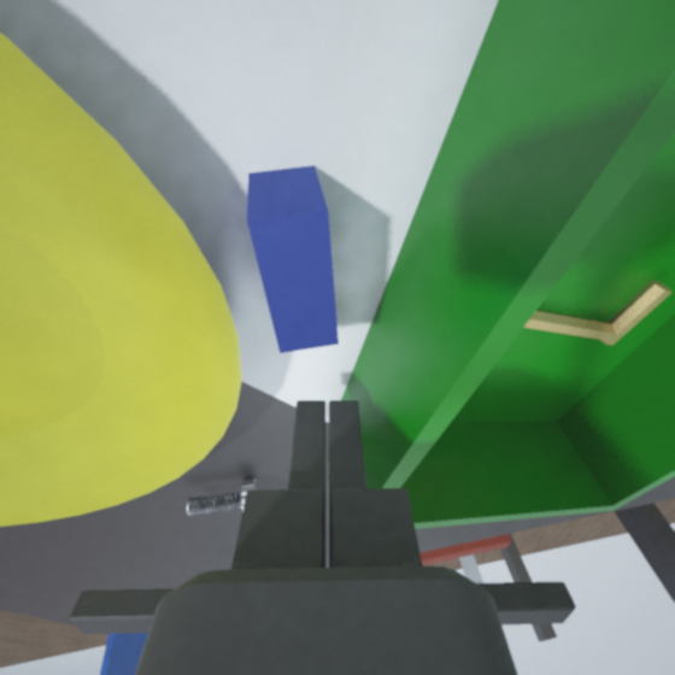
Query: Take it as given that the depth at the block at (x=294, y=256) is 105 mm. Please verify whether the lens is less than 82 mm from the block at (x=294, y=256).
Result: No.
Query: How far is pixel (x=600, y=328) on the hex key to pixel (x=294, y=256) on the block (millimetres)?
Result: Around 167 mm.
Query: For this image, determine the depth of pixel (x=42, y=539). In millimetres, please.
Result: Around 279 mm.
